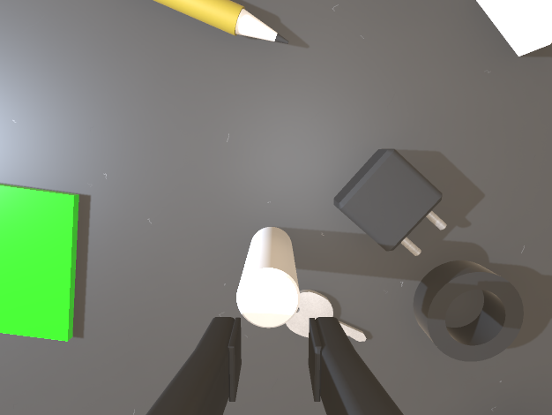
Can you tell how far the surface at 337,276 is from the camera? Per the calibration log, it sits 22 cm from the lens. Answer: 22 cm
